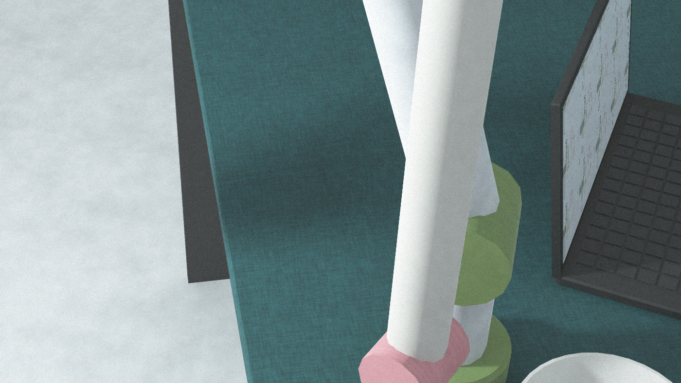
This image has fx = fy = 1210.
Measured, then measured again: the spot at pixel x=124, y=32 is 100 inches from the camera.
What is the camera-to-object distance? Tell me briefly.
Using the given value, 100 inches.

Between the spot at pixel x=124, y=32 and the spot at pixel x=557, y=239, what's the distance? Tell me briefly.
65.8 inches

